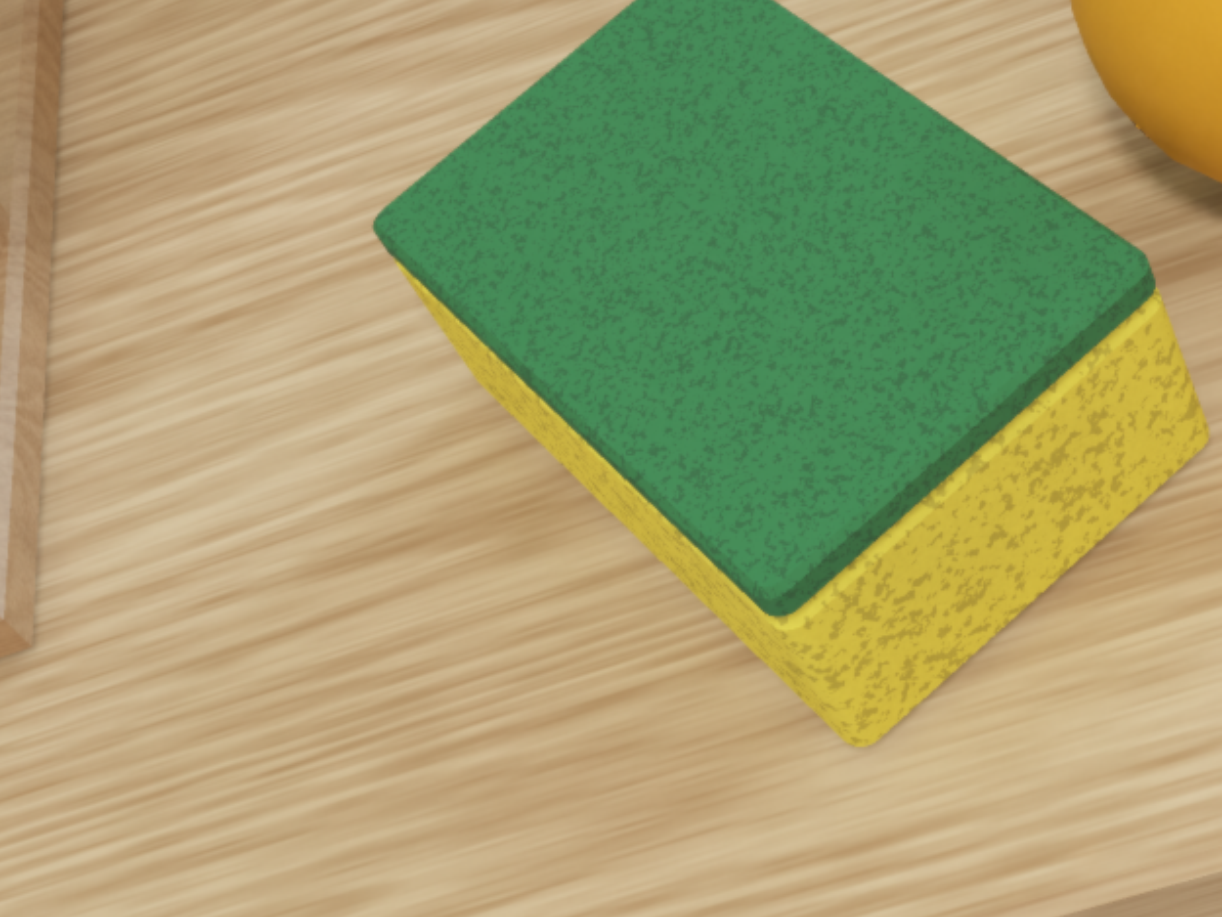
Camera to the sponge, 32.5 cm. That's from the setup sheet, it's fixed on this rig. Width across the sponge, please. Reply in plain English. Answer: 6.9 cm
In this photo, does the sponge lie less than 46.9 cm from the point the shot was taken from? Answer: yep
